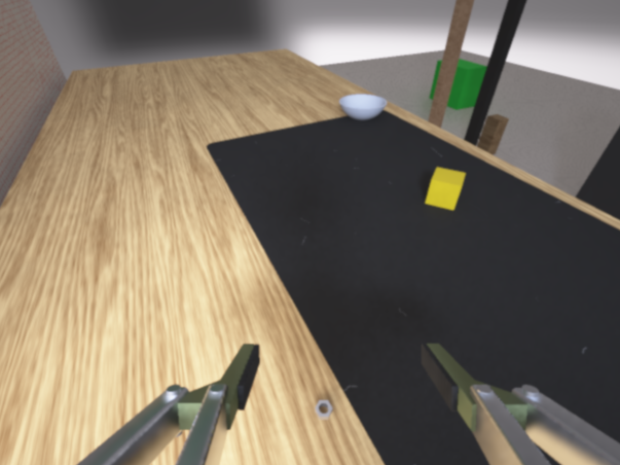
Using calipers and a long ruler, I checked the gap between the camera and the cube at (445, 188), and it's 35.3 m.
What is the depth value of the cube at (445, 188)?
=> I think there's been a mix-up: it looks like 35.3 centimeters, not 35.3 m.
